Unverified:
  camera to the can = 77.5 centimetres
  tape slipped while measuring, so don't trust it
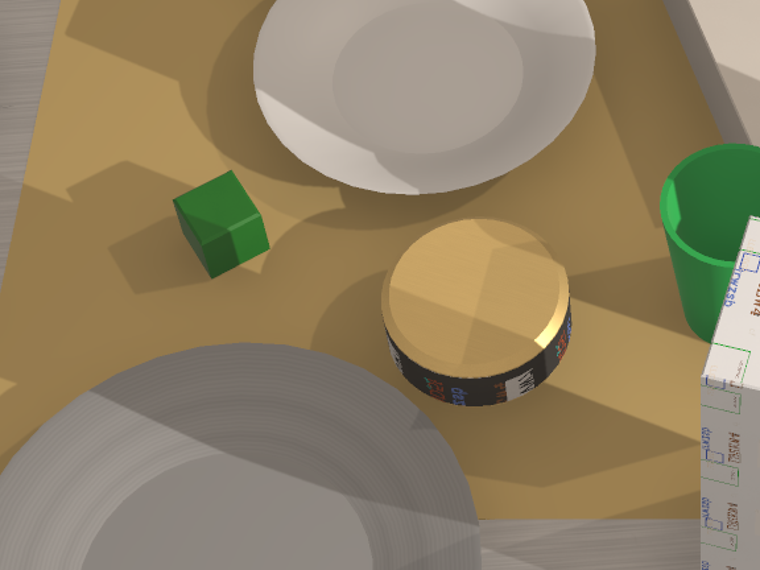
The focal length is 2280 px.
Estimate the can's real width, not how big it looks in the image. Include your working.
Depth ~ 101.7 cm
Opposite edges: (384, 321), (569, 302)
Span in the image = sqrt((569 - 384)**2 + (321 - 302)**2) = 186 px
Real span = depth * span in the image / focal length = 101.7 * 186 / 2280 = 8.3 cm
